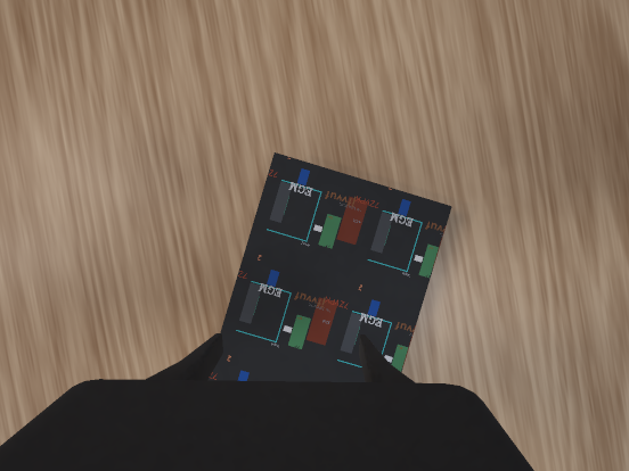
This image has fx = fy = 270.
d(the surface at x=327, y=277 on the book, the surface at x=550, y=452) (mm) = 225
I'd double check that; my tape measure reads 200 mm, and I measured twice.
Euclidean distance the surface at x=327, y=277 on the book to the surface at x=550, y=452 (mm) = 200
